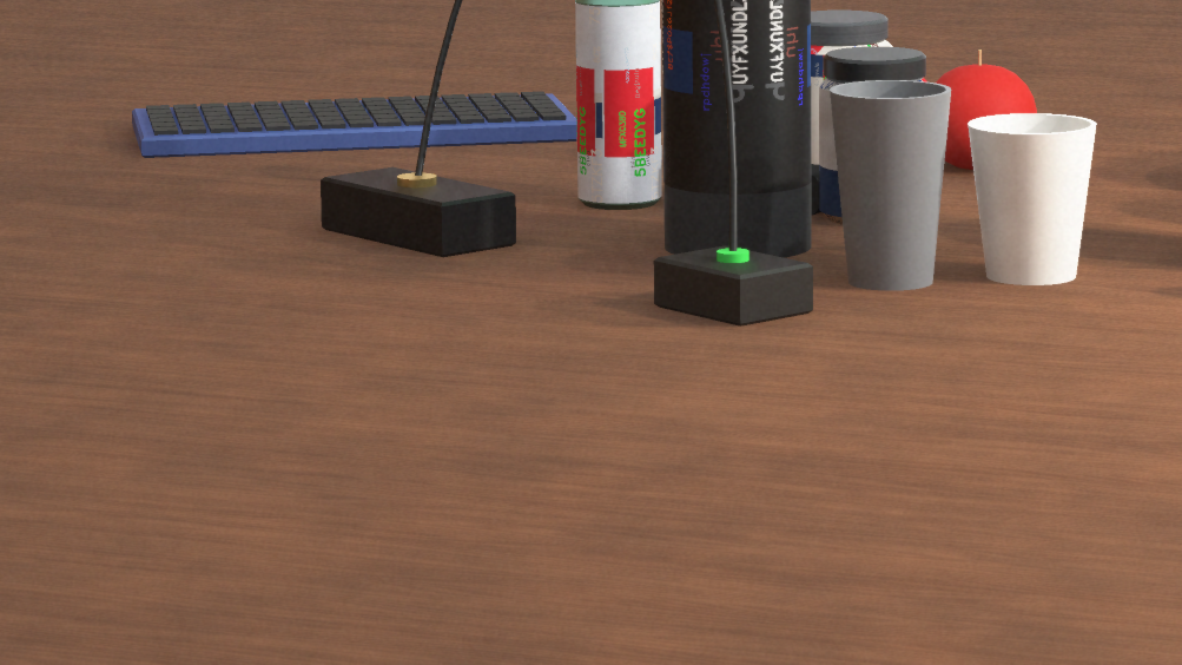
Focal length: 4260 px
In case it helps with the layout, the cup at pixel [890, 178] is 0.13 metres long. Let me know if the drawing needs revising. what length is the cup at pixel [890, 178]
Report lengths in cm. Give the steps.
Real size ≈ 13.0 cm (given)
Answer: 13.0 cm
